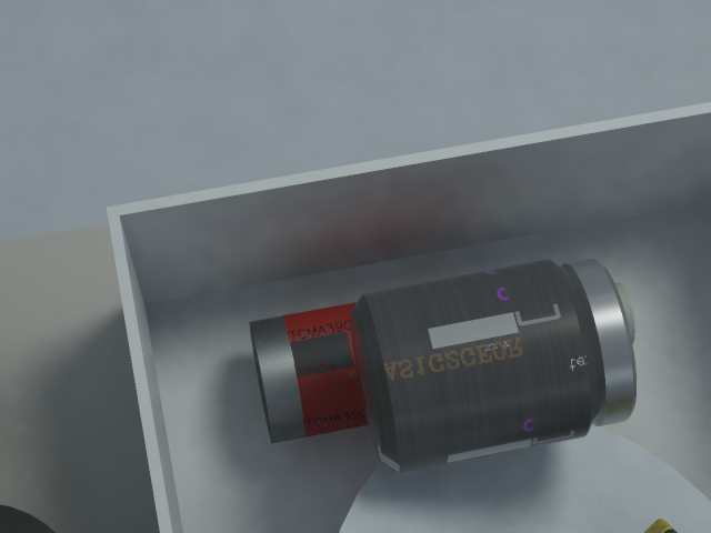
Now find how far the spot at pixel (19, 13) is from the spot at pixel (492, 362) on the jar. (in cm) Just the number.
137.3
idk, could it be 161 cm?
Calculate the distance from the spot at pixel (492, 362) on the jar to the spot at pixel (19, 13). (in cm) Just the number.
137.3
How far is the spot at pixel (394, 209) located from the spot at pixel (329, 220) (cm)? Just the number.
3
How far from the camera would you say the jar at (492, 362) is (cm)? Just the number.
57.1
